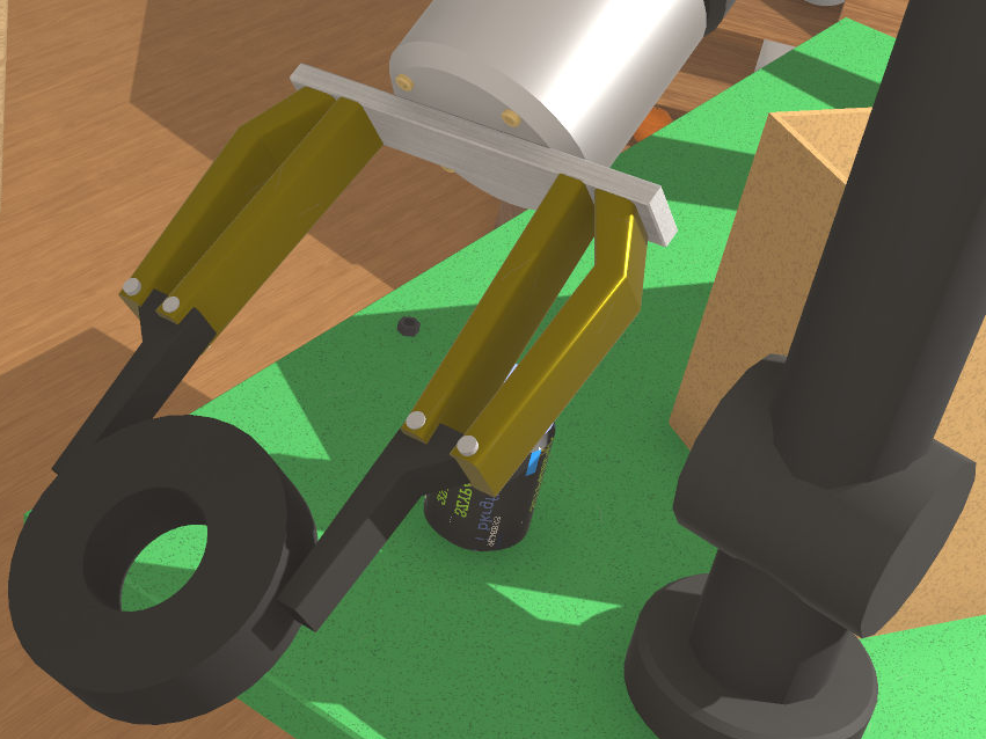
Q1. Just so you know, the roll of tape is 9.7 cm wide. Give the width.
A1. 9.7 cm

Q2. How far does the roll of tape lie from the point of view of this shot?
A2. 59.5 cm

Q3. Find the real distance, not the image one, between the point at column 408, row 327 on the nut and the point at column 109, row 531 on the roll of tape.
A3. 103.9 cm

